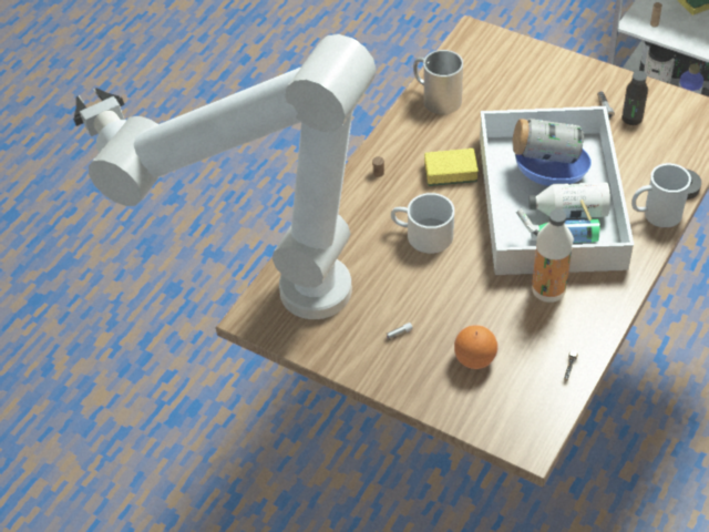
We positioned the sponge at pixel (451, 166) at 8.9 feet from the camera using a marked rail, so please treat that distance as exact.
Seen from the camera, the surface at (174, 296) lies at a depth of 11.8 feet.
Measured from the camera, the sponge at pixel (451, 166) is 8.9 feet away.
